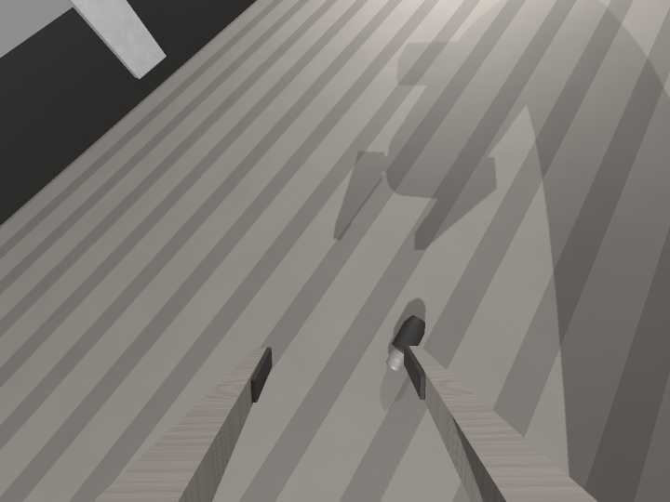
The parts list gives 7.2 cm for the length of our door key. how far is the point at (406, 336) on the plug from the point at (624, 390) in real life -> 13.1 cm.
